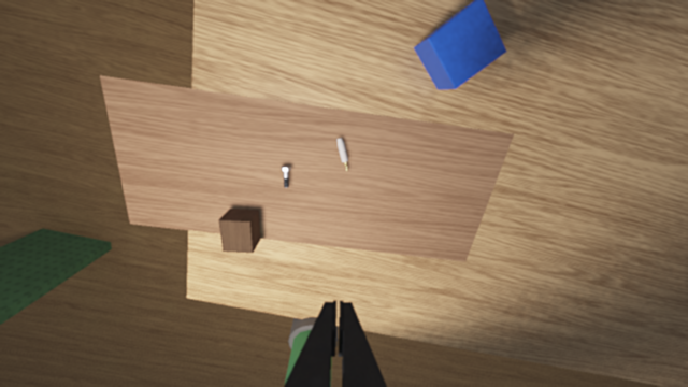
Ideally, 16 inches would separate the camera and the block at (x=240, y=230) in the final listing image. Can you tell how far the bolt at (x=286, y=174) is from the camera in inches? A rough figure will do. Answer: 14 inches
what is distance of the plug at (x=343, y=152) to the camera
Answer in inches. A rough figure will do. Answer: 14 inches
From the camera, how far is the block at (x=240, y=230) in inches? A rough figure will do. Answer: 14 inches
